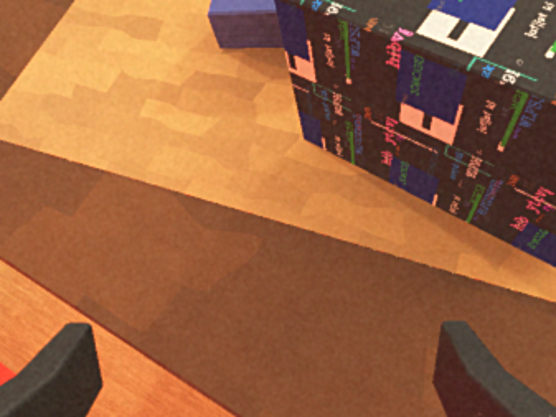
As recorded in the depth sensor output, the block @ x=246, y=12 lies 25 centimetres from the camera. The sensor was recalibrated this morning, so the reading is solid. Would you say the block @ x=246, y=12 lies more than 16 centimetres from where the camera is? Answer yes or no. yes
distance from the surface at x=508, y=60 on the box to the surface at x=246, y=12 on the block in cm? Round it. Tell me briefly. It comes to 16 centimetres.
